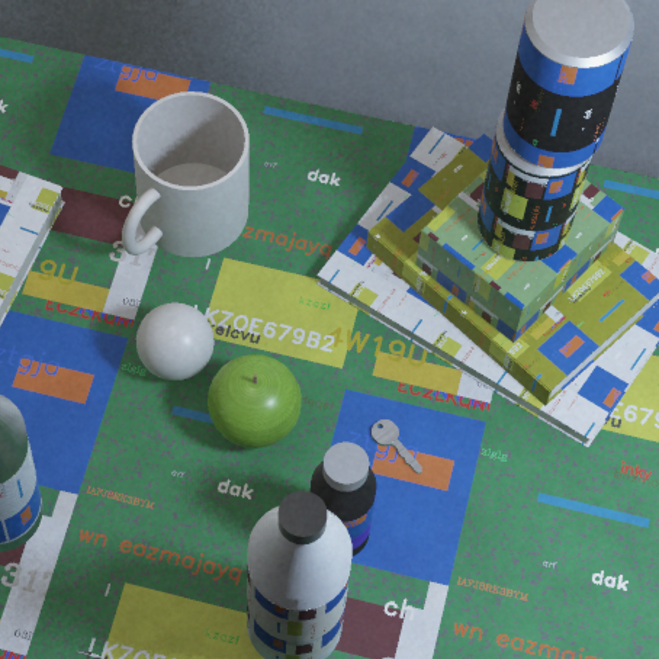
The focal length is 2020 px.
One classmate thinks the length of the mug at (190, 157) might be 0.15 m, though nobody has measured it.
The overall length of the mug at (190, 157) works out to 0.13 m.
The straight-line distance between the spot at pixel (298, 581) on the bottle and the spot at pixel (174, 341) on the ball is 0.25 m.
